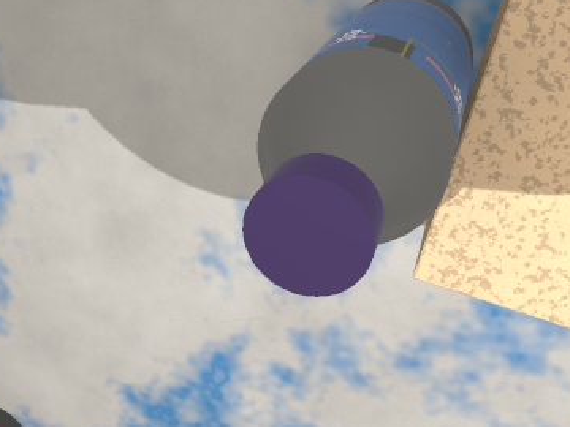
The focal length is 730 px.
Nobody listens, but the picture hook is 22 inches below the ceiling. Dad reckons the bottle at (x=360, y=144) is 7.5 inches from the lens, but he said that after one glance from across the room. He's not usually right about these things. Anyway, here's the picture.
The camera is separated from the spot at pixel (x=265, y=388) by 15.6 inches.
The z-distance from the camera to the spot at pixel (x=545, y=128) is 9.2 inches.
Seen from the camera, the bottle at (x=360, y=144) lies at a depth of 6.8 inches.
